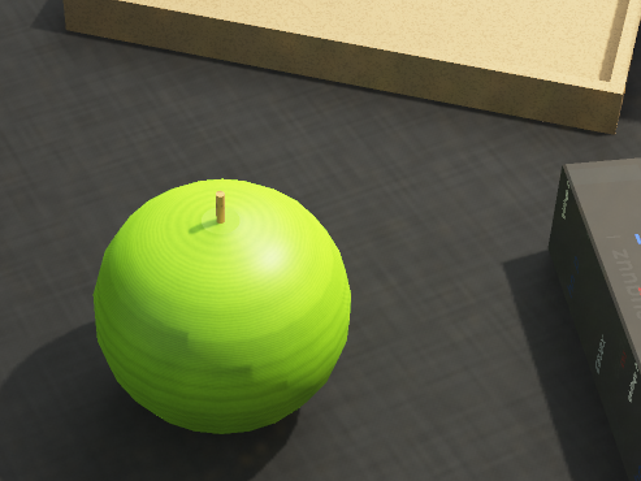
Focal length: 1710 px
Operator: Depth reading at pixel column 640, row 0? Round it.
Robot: About 64 cm.
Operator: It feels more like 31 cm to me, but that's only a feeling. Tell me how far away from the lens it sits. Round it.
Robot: About 64 cm.
